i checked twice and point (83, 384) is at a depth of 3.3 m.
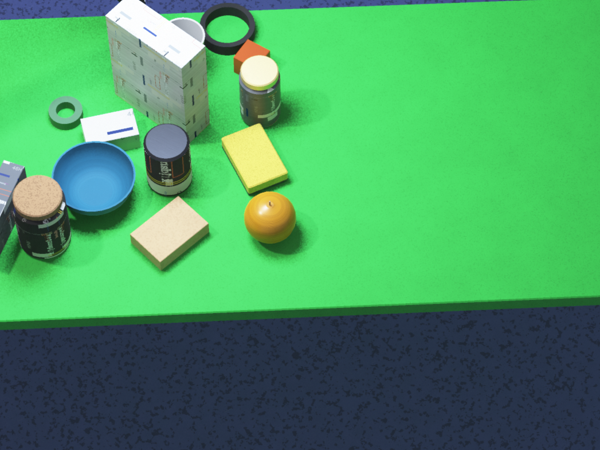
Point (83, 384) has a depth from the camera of 3.3 m.
